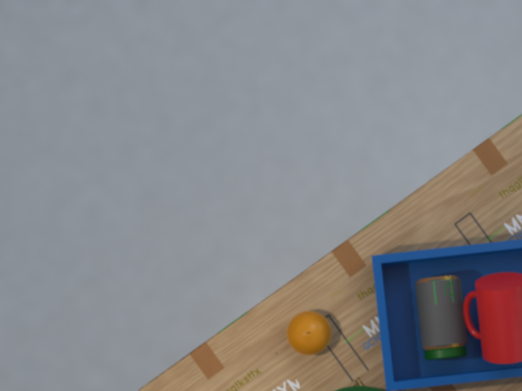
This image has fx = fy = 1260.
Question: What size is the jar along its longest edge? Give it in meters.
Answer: 0.12m.

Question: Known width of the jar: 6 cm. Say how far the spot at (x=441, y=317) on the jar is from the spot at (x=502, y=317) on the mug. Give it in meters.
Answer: 0.1m.

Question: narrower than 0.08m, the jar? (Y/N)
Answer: Y.

